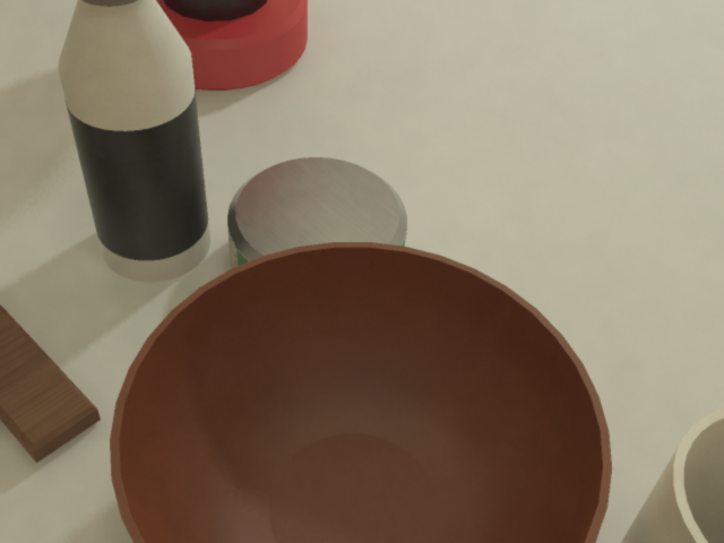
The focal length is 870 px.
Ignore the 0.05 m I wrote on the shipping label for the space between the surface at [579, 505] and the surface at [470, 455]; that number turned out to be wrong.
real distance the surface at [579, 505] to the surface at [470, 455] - 0.06 m
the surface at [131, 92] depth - 0.34 m
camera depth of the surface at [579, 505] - 0.3 m
